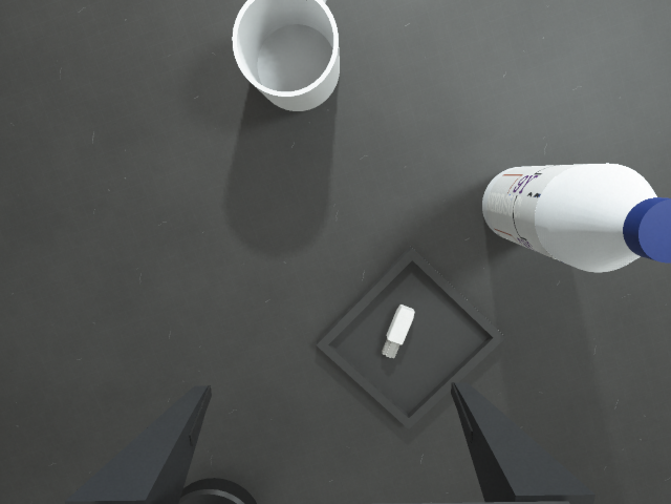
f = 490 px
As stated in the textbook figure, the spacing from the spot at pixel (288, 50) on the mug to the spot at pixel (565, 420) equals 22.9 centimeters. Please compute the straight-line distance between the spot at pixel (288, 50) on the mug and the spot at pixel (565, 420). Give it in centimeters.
I get 22.9 centimetres.
